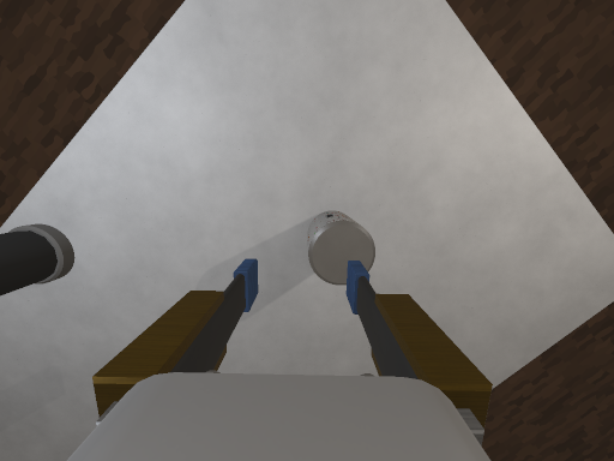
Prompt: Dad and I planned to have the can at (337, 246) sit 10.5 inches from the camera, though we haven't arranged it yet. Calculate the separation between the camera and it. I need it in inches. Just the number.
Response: 9.8

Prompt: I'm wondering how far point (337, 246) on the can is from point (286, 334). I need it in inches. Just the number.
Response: 8.8

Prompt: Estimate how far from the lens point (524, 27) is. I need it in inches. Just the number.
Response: 44.4

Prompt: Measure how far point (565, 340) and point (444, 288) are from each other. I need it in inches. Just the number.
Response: 73.1

